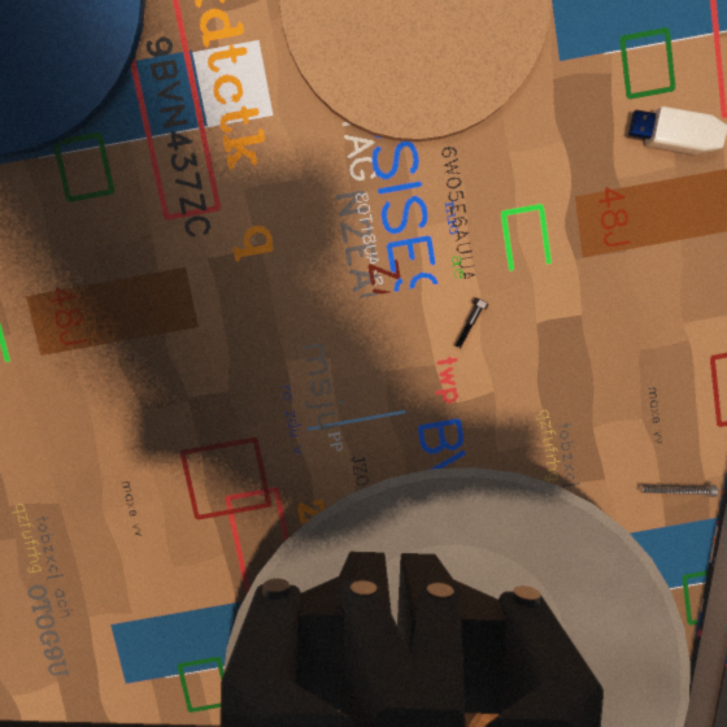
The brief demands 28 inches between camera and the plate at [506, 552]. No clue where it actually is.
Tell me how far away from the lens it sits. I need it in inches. The z-distance from the camera to the plate at [506, 552] is 7.9 inches.
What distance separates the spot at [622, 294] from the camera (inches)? Along the camera's viewing axis, the spot at [622, 294] is 7.7 inches out.
